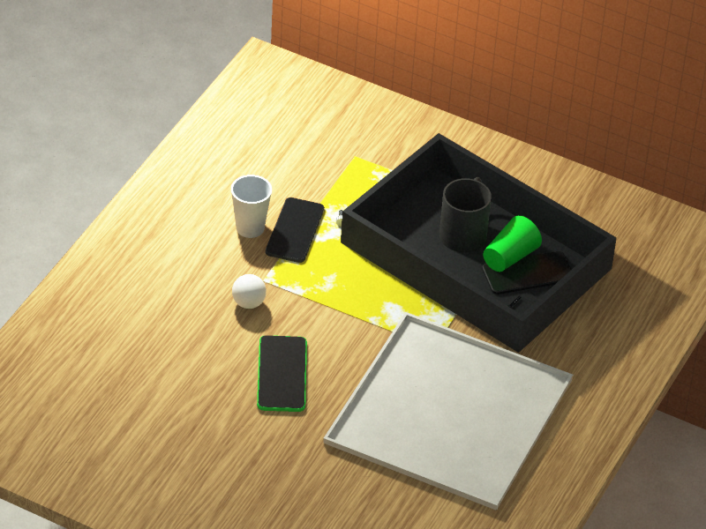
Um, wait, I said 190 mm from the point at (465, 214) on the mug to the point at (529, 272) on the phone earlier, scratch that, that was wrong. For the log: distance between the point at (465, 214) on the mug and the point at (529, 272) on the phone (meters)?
approximately 0.15 m
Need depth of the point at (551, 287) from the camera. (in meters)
approximately 5.03 m
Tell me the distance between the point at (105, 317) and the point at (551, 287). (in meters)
approximately 0.75 m
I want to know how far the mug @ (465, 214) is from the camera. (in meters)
approximately 5.02 m
